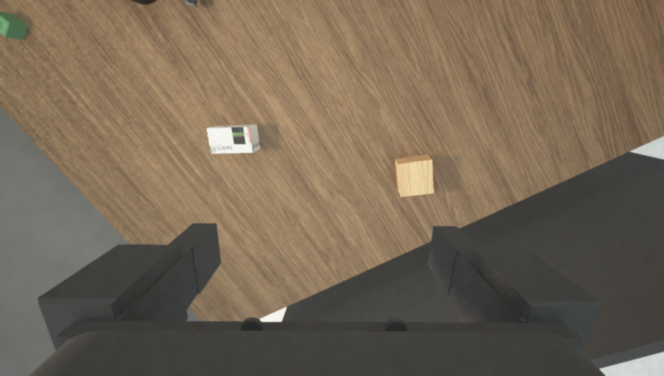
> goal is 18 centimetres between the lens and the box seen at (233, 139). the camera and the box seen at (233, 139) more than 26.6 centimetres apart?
Yes
